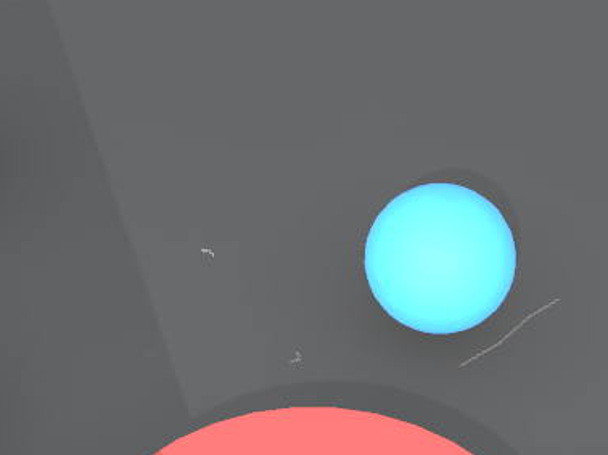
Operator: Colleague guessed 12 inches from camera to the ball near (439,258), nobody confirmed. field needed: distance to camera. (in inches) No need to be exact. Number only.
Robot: 15
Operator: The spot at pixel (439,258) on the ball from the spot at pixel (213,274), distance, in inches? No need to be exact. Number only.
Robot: 3
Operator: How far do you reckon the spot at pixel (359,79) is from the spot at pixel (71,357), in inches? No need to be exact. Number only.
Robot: 6
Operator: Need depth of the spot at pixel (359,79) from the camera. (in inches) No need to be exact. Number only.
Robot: 20
